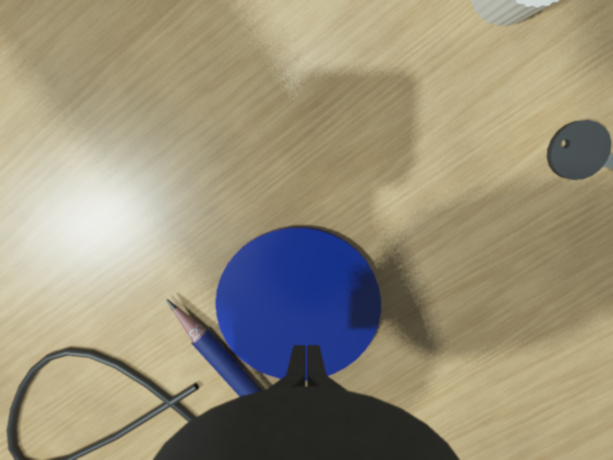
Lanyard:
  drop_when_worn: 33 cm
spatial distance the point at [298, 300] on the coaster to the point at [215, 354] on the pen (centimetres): 5.1
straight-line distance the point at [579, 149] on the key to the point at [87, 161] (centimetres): 23
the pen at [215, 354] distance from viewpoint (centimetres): 18.4
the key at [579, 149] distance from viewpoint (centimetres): 16.4
